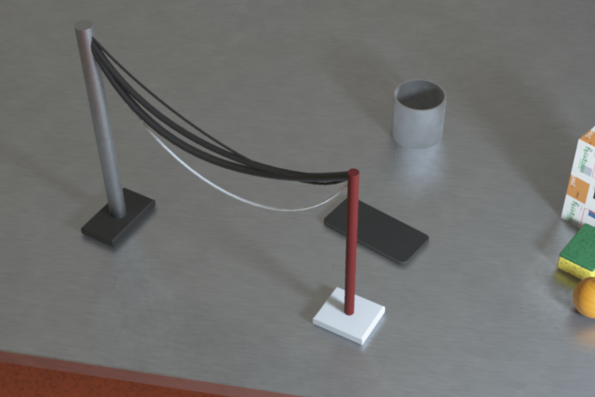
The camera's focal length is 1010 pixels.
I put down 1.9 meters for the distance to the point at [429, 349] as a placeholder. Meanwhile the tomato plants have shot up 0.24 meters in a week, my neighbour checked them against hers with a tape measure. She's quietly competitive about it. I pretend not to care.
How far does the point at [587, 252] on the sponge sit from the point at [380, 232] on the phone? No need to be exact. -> 0.3 meters.
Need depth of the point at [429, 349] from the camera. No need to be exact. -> 1.4 meters.
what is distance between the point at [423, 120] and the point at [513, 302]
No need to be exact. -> 0.4 meters.
